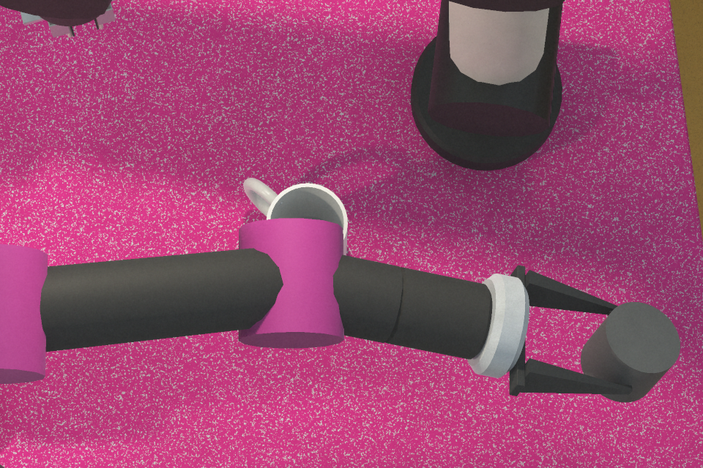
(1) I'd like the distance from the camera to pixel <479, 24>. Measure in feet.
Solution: 5.1
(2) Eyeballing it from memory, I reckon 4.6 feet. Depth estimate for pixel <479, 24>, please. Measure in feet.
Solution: 5.1
